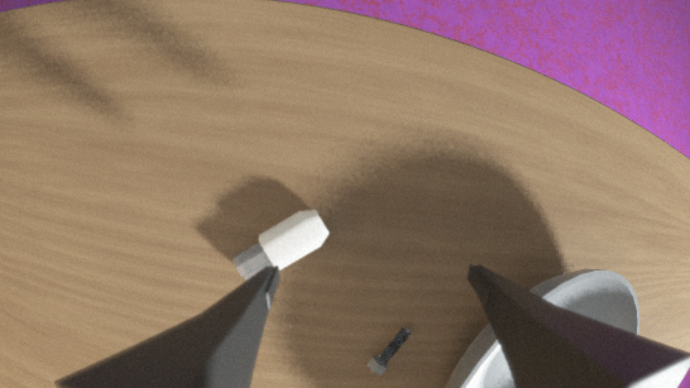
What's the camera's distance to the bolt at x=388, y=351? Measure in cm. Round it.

Roughly 15 cm from the viewpoint.

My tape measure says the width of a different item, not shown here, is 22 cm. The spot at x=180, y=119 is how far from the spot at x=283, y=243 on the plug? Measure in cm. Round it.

approx 7 cm

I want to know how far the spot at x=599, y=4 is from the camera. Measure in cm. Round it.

The spot at x=599, y=4 sits about 100 cm away.

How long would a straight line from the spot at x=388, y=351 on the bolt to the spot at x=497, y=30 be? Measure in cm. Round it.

They're about 111 cm apart.

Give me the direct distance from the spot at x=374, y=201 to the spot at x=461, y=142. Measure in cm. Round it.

I get 5 cm.

